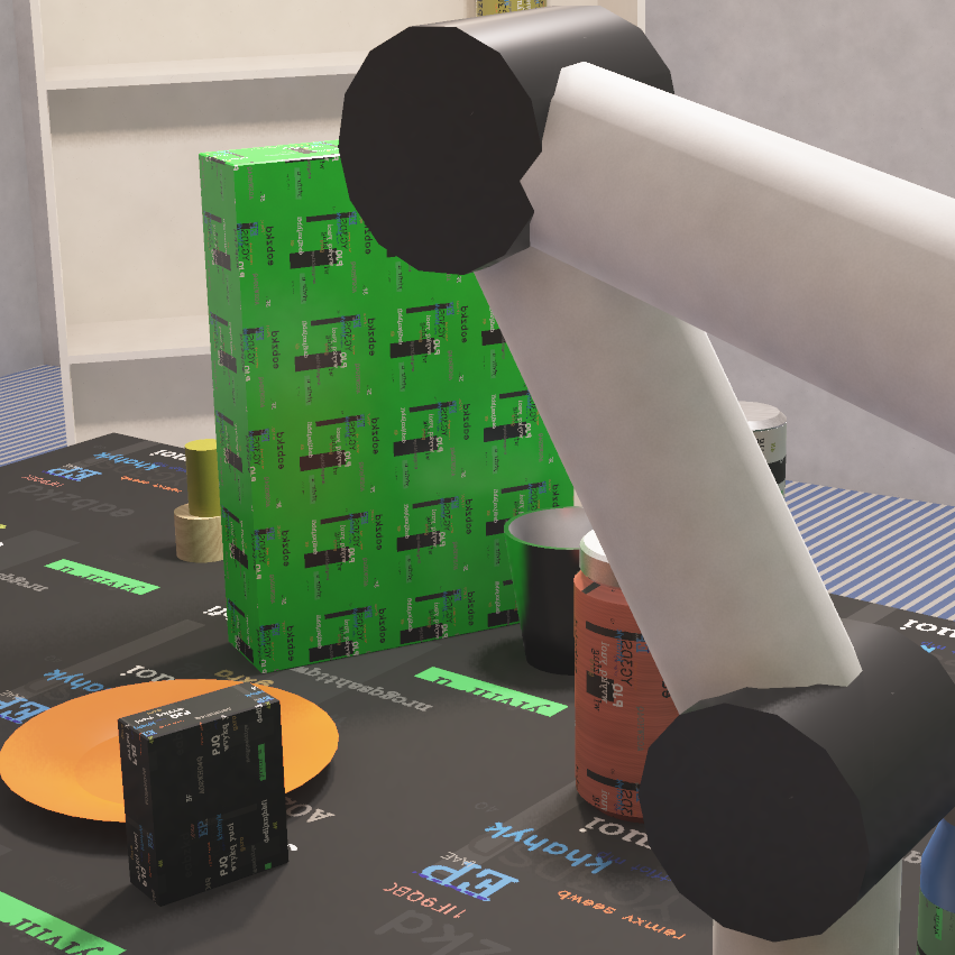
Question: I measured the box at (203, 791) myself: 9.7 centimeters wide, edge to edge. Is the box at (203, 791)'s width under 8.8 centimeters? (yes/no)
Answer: No

